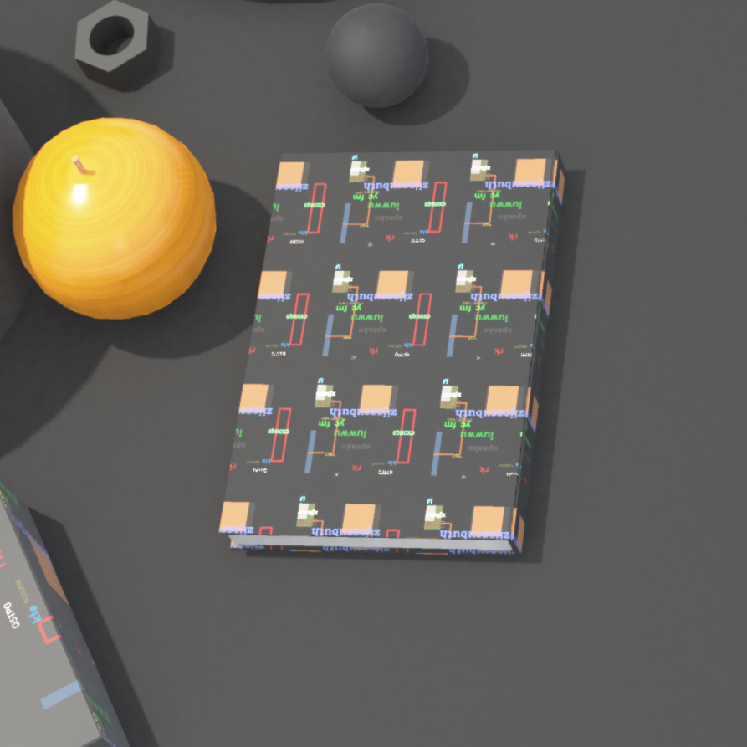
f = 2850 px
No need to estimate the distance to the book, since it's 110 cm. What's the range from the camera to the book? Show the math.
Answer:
Distance ≈ 110.0 cm (given)
So the depth is 110.0 cm.
